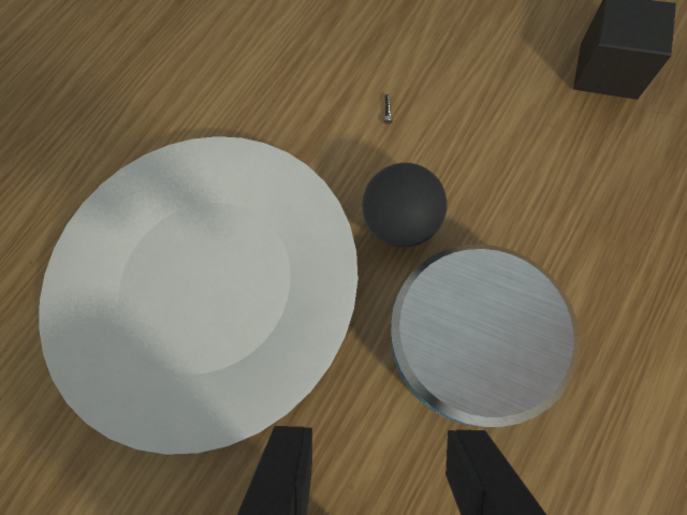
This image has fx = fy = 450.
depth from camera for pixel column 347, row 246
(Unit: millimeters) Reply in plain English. The range from the camera to pixel column 347, row 246 is 246 mm.
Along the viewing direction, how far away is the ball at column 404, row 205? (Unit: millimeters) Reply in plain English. Seen from the camera, the ball at column 404, row 205 lies at a depth of 220 mm.
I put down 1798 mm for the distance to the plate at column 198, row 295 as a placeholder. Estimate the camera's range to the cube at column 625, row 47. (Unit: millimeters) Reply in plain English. The cube at column 625, row 47 has a depth from the camera of 244 mm.
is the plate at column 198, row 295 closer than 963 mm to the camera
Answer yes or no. Yes.
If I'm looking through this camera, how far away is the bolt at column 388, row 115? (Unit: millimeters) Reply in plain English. The bolt at column 388, row 115 sits 285 mm from the camera.
